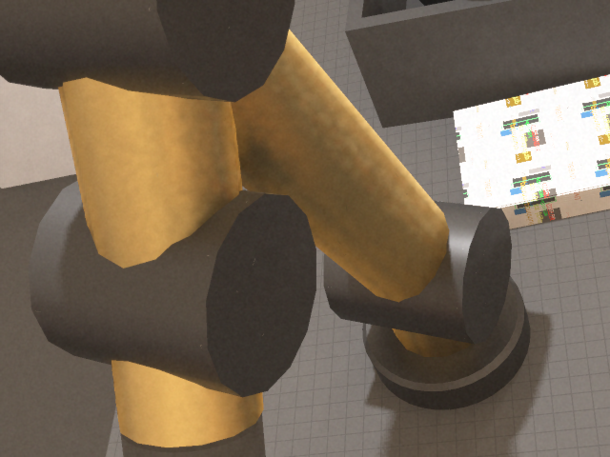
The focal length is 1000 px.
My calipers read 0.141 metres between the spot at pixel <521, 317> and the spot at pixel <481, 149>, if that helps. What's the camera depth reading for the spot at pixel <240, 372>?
0.35 metres
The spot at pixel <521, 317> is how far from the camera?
0.572 metres
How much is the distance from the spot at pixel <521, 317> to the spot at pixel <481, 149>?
0.141 metres
